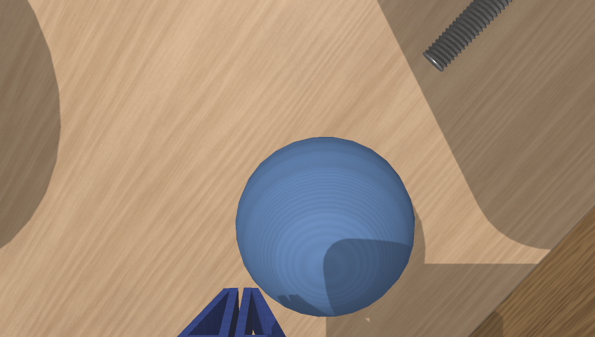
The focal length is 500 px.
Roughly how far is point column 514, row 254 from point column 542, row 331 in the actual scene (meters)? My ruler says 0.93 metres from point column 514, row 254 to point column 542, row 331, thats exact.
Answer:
It comes to 0.93 metres.
